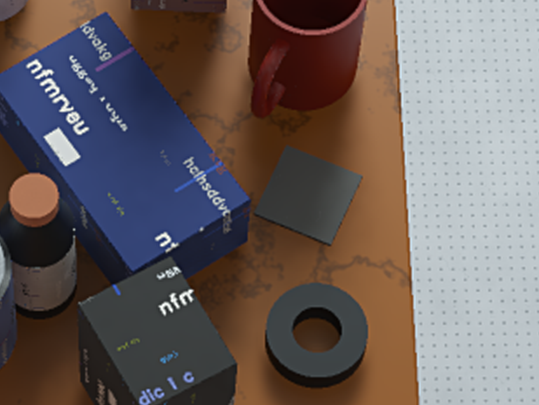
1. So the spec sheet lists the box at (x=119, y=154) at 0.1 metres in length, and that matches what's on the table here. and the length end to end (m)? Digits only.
0.1
